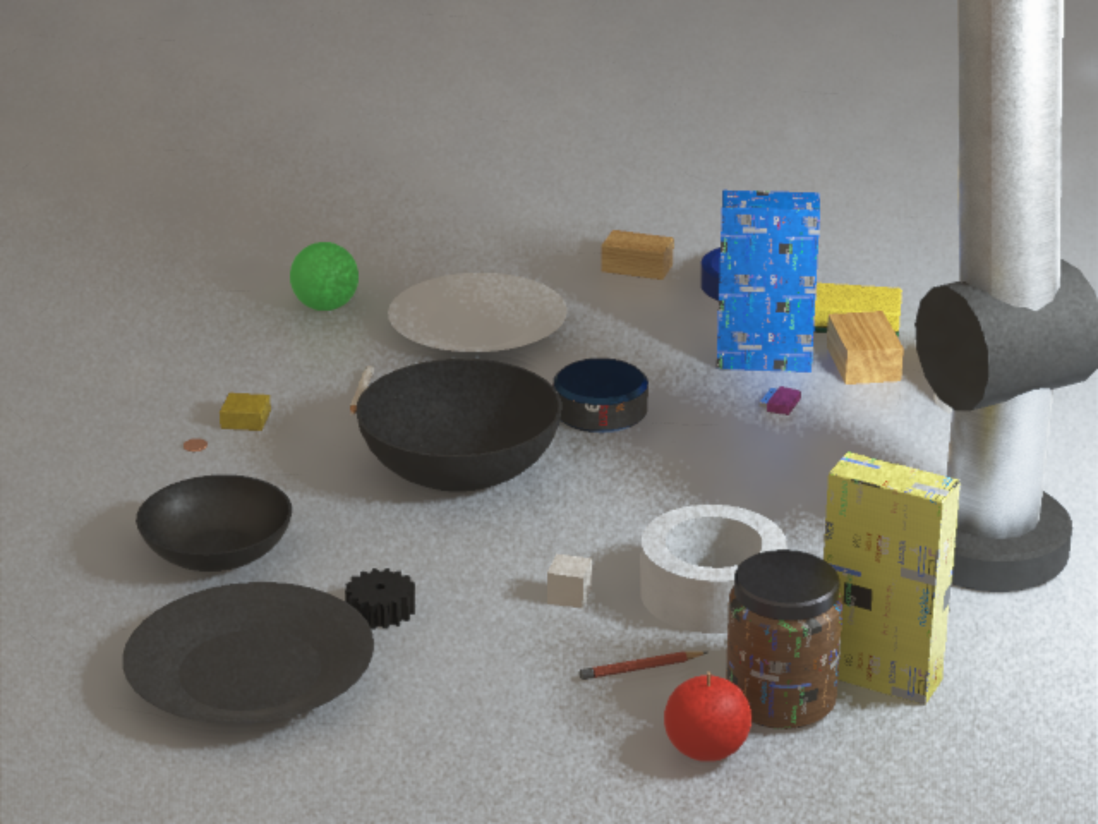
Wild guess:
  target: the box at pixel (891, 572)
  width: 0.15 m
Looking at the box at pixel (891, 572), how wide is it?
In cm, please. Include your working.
Depth ≈ 173.9 cm
Edges: (838, 574), (949, 584)
Size in pixels = √((949 - 838)² + (584 - 574)²) = 111 px
Focal length ≈ 2410 px
Real size = depth × size in pixels / focal length = 173.9 × 111 / 2410 = 8.0 cm
